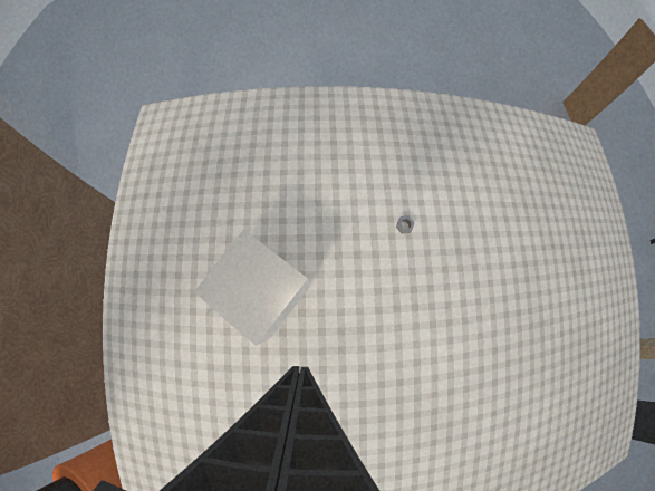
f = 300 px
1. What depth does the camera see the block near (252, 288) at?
8.5 inches
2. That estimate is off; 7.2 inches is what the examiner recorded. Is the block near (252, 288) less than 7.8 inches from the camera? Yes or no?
yes
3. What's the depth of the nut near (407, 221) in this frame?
9.9 inches
